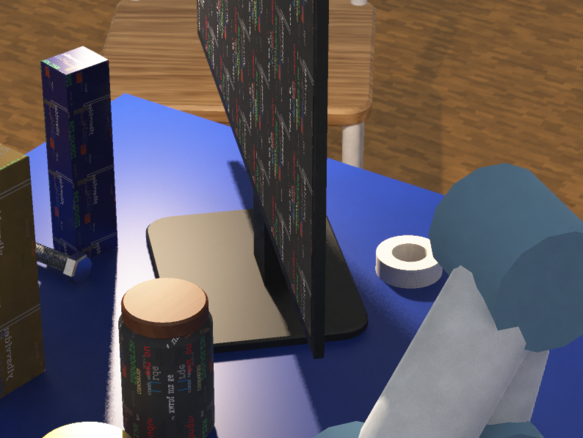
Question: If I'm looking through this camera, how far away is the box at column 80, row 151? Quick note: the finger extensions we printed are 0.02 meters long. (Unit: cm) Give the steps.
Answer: Actual size ≈ 5.8 cm
Endpoints: (47, 155), (112, 150)
Size in pixels = √((112 − 47)² + (155 − 150)²) = 65 px
Focal length ≈ 2010 px
Distance = focal length × actual size / size in pixels = 2010 × 5.8 / 65 = 179.4 cm
